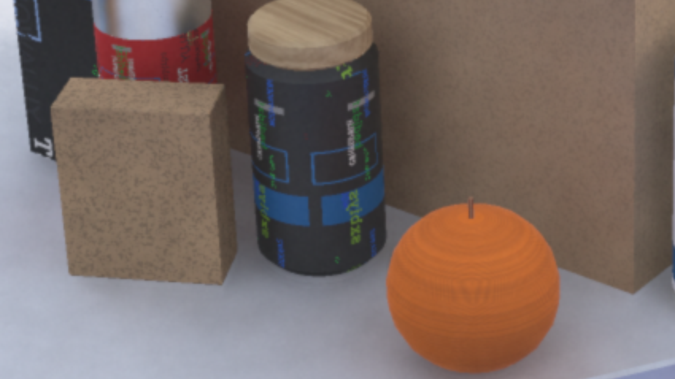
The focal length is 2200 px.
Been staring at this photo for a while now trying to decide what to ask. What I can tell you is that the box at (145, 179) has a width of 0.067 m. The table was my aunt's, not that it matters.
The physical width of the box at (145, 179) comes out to 0.067 m.
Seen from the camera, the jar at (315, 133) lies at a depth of 0.835 m.
